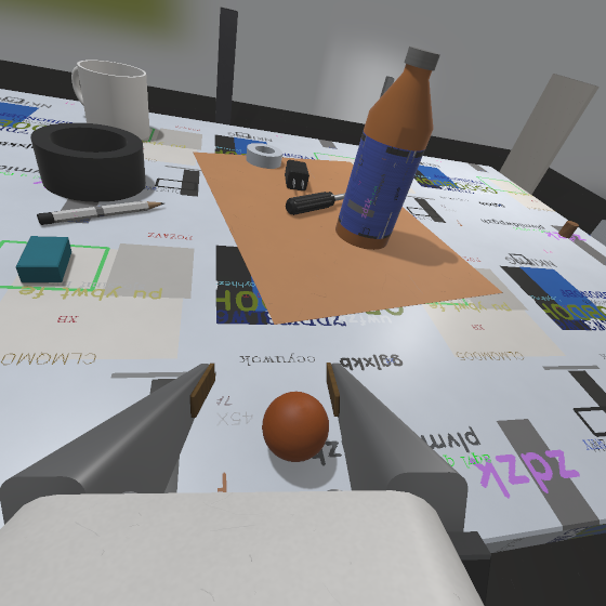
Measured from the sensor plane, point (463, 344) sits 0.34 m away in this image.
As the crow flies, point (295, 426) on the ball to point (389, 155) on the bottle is 0.291 m.
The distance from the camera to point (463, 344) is 0.34 m.
